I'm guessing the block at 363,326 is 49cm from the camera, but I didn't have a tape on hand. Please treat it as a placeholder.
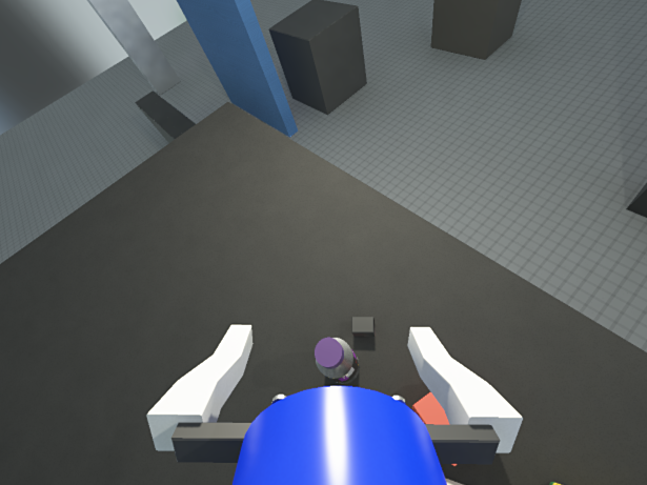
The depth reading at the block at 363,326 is 39cm.
